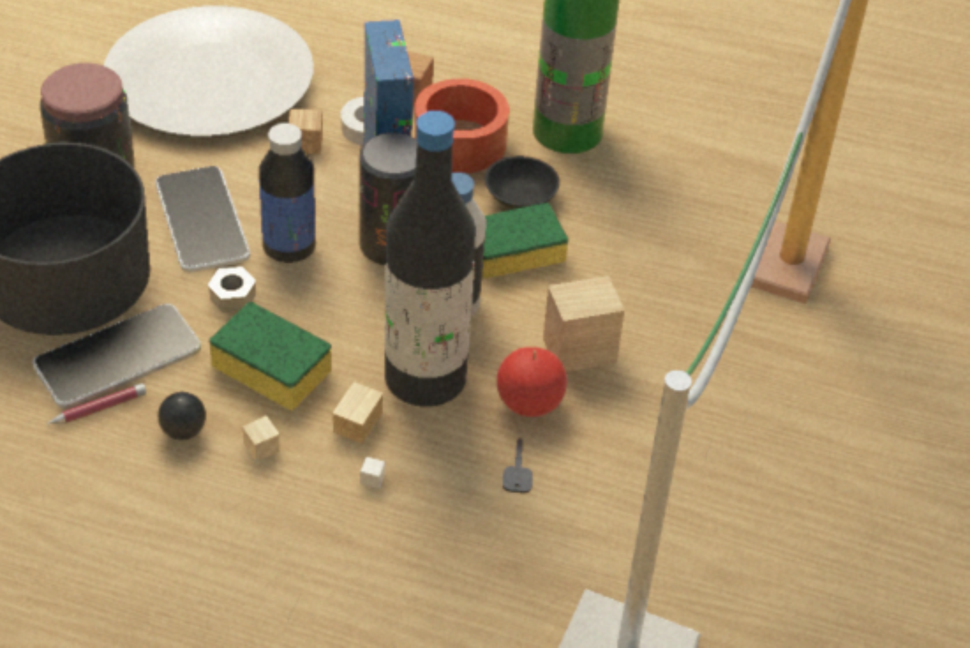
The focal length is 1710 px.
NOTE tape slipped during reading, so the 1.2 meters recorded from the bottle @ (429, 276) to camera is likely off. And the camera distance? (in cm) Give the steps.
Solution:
True size ≈ 7.5 cm
Endpoints: (386, 258), (474, 260)
Apparent size = sqrt((474 - 386)^2 + (260 - 258)^2) = 88 px
Depth = focal length * true size / apparent size = 1710 * 7.5 / 88 = 145.7 cm
